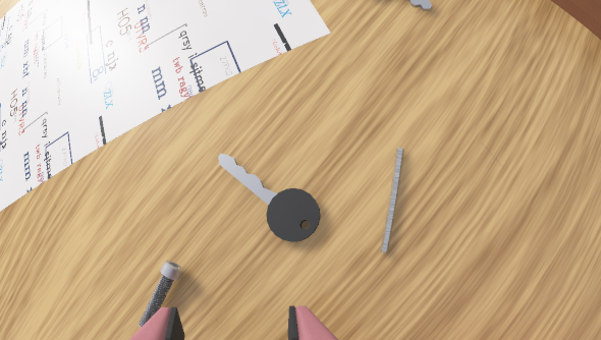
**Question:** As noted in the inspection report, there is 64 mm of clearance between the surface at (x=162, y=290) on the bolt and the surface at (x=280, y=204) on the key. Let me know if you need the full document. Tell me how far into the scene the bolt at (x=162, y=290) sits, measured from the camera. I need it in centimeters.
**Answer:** 13.4

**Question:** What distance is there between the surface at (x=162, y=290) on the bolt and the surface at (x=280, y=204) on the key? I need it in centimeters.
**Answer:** 6.4

